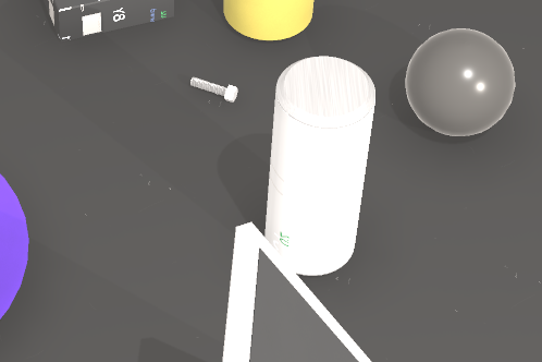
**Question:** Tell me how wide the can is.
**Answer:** 2 inches.

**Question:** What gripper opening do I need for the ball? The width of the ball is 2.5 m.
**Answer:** About 2.5 inches, going by the photo. Is 2.5 m a typo?

